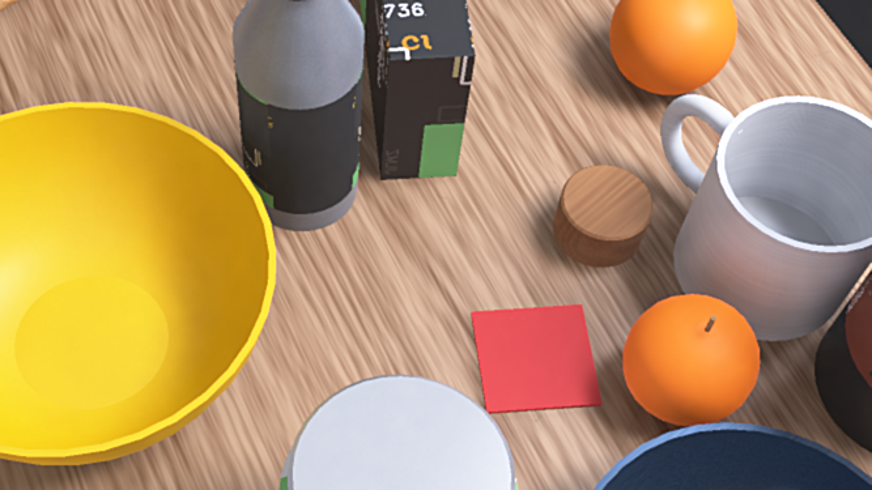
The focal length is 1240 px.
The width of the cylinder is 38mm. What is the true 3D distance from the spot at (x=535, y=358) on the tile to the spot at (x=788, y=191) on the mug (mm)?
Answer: 140mm.
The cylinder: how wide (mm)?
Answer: 38mm.
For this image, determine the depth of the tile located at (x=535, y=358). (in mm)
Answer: 512mm.
